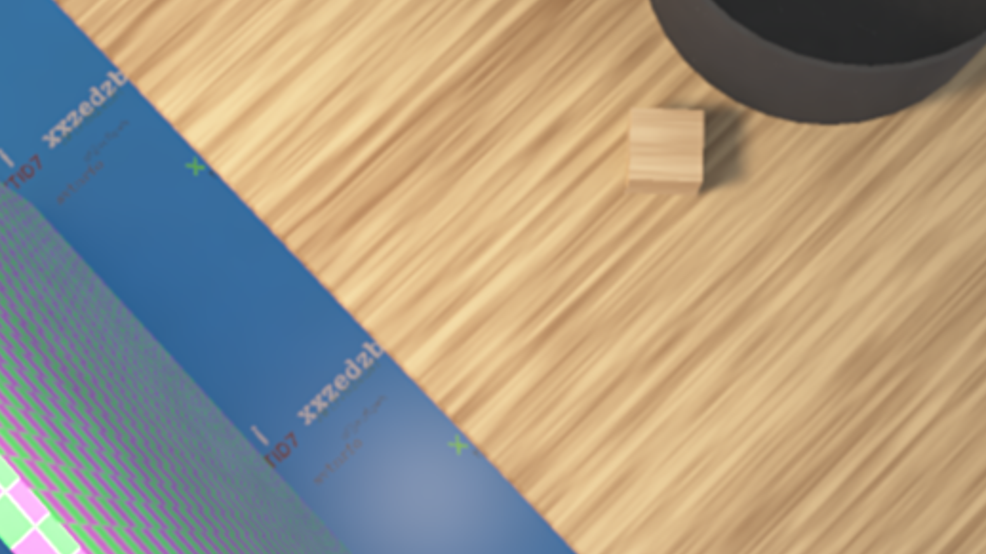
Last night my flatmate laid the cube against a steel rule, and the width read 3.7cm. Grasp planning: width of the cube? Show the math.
Real size: about 3.7 cm (given)
No estimate is needed, so the answer is 3.7 cm.
